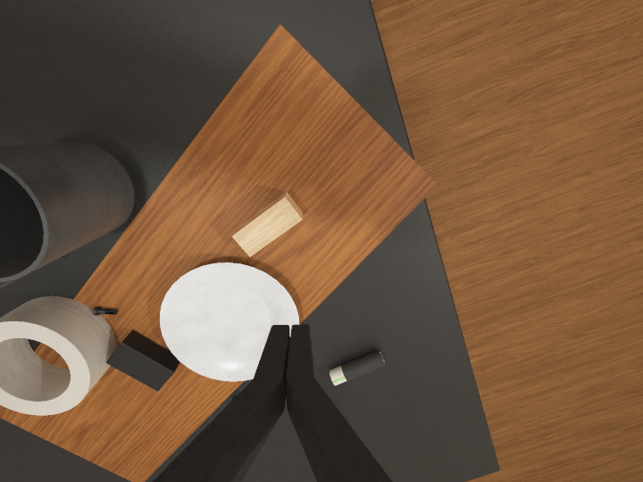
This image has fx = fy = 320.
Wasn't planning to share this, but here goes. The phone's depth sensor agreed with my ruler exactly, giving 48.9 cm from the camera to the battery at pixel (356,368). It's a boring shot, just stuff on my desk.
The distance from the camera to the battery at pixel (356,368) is 48.9 cm.
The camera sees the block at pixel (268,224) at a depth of 39.2 cm.
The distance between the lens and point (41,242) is 36.1 cm.
